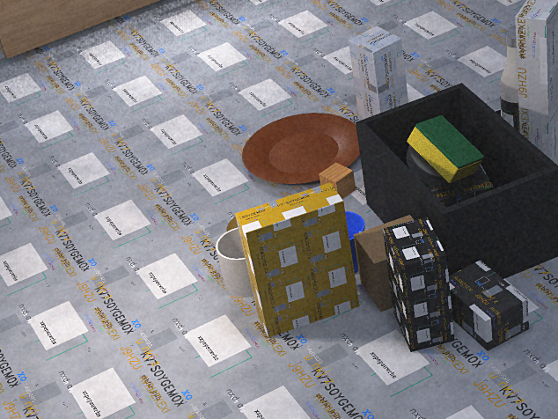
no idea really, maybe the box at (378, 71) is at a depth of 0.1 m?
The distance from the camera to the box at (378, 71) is 2.21 m.
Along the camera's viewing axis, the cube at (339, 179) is 2.17 m out.
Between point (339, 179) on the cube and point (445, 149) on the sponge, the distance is 0.26 m.
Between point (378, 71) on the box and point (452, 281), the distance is 0.49 m.
